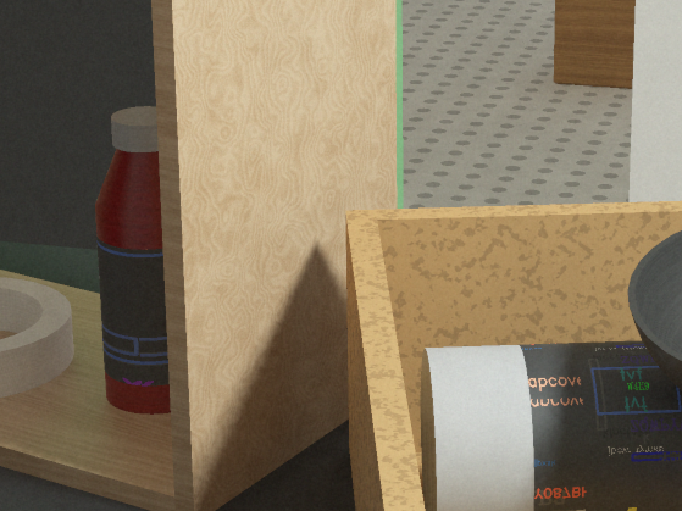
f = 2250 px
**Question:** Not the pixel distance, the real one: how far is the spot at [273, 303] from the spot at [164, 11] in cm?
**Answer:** 16.4

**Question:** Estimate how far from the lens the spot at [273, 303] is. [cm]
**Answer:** 102.3

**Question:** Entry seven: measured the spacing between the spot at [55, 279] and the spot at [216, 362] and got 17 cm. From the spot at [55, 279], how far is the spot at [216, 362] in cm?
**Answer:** 17

